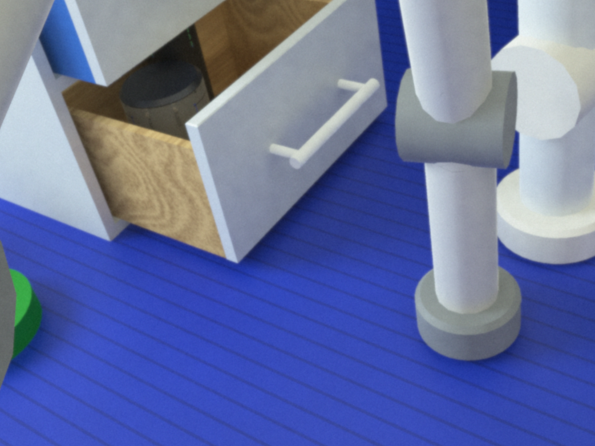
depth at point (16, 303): 26.5 inches
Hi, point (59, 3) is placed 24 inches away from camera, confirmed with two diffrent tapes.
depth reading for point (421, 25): 16.4 inches
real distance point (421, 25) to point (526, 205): 10.8 inches
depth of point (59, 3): 24 inches
